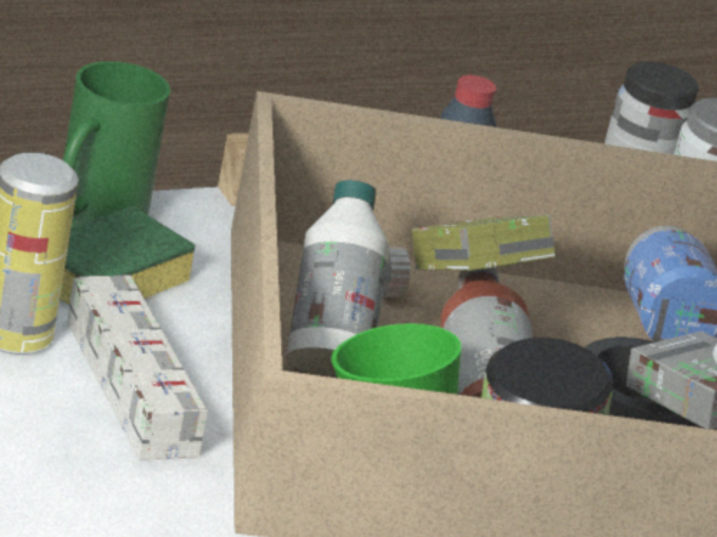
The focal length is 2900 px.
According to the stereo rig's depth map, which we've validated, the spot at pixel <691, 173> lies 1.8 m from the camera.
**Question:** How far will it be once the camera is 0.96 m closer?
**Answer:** 0.84 m.

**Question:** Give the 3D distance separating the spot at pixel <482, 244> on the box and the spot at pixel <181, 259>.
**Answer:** Roughly 0.19 m.

